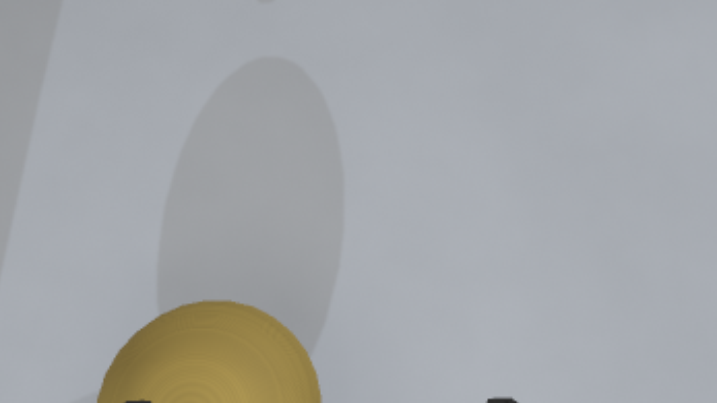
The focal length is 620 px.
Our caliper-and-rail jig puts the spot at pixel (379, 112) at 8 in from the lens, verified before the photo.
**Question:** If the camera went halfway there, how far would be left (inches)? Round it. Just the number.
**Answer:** 4

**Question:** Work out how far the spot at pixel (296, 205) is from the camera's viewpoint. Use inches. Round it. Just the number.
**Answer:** 8

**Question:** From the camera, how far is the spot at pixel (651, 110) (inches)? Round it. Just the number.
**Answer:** 8

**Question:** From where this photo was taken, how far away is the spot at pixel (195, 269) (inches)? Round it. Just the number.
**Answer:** 7

